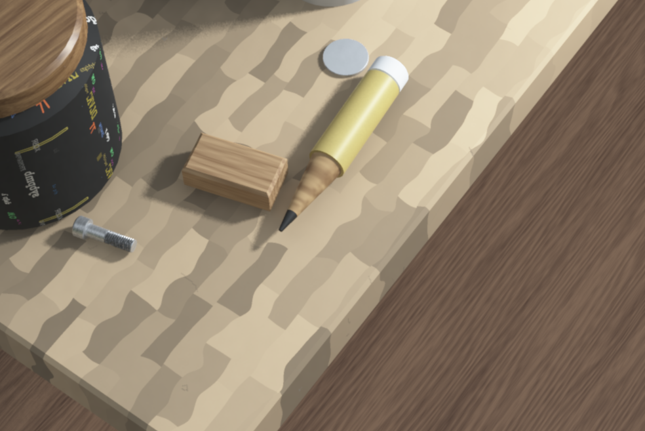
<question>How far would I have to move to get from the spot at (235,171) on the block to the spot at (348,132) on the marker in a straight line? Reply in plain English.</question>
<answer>52 mm</answer>
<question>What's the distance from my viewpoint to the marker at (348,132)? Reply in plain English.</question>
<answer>Looks like 642 mm.</answer>
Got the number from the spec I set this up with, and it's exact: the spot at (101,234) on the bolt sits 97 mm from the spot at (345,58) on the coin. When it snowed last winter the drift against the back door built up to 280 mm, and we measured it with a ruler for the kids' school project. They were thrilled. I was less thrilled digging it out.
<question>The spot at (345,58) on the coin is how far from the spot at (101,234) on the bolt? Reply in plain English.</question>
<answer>I get 97 mm.</answer>
